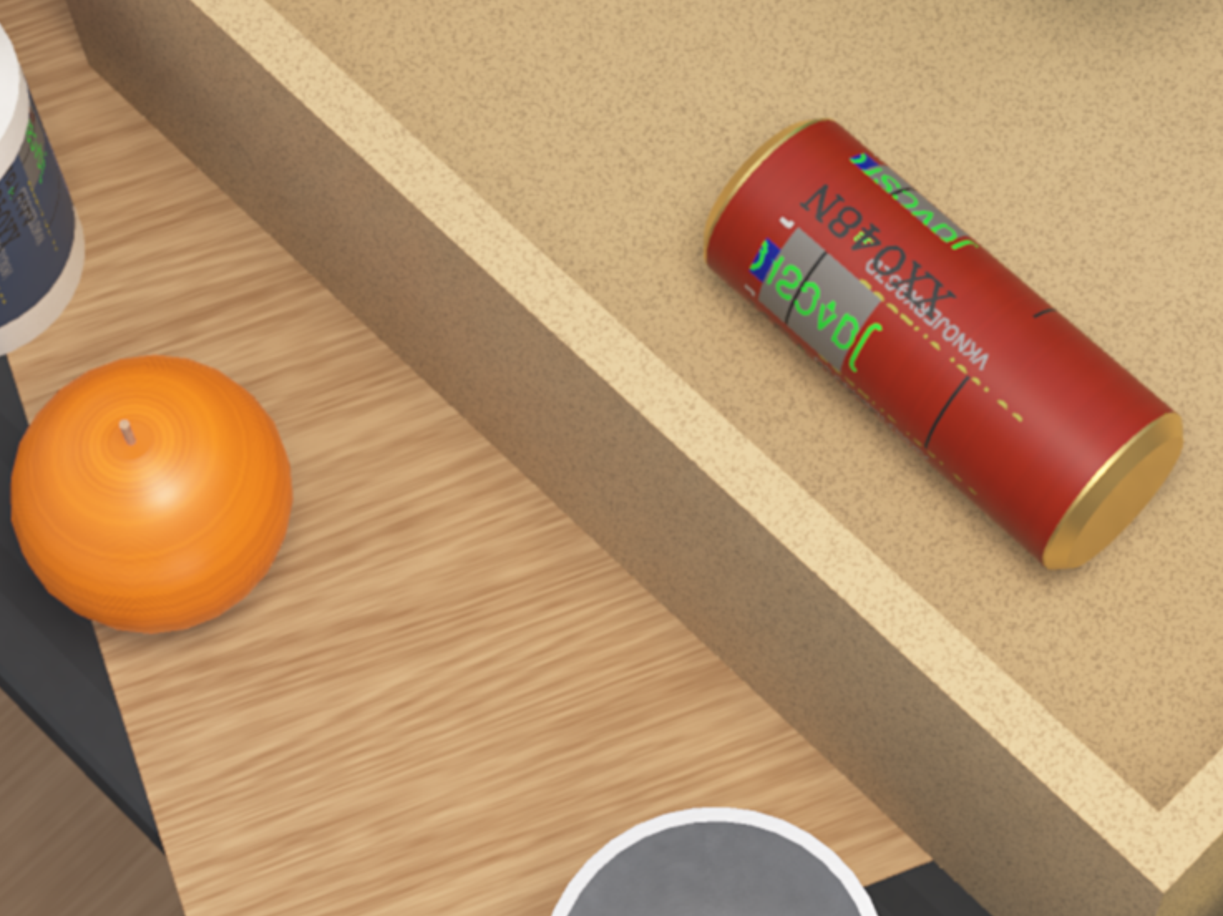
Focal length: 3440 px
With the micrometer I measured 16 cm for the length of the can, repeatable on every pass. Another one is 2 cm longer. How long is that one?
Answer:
18 cm.
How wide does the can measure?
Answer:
5.9 cm.
